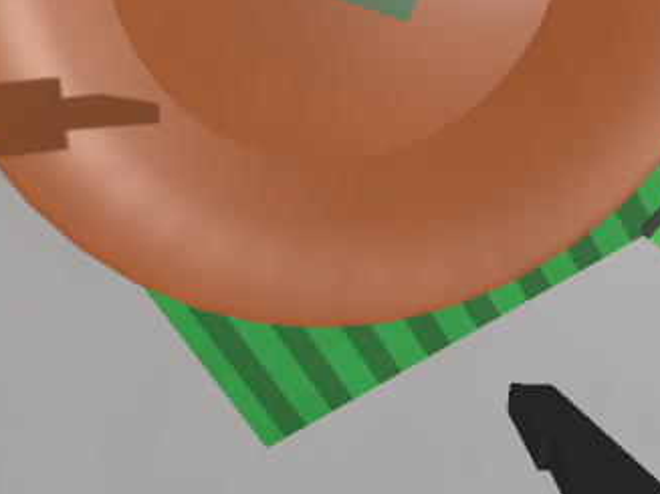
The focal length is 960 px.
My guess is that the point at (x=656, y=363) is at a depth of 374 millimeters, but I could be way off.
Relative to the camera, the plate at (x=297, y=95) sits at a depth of 289 millimeters.
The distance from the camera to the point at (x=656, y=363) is 352 millimeters.
